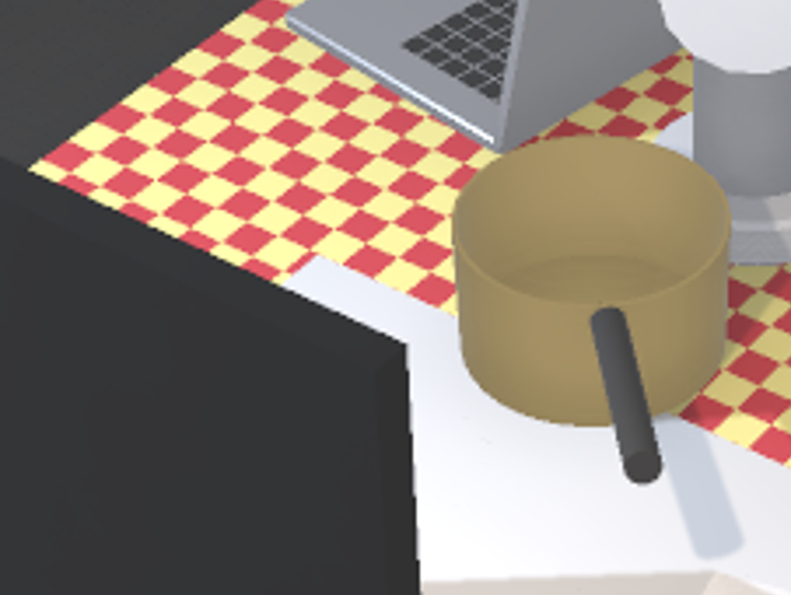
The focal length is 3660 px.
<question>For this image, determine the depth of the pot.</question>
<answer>~233 cm</answer>
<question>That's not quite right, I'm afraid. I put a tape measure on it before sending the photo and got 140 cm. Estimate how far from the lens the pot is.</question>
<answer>140 cm</answer>
